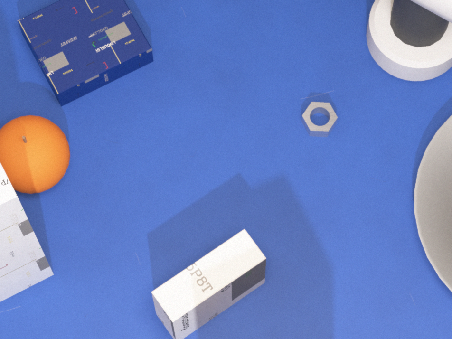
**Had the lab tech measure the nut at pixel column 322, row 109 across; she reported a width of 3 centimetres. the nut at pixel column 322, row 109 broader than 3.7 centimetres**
no

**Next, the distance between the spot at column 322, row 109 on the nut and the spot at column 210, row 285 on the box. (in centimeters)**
20.8 centimetres

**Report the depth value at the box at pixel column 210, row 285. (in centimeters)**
109 centimetres

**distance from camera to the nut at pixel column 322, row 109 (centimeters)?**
121.3 centimetres

